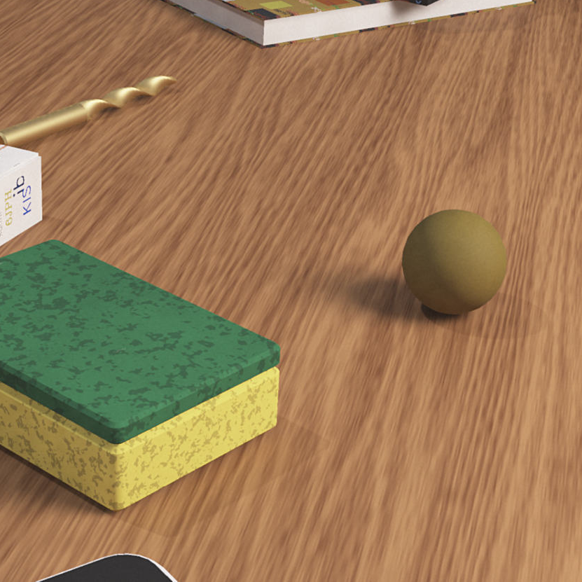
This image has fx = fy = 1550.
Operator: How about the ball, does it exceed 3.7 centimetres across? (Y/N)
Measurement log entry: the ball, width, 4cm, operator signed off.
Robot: Y
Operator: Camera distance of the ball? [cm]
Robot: about 58.5 centimetres
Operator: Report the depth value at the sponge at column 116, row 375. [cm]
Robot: about 48.1 centimetres
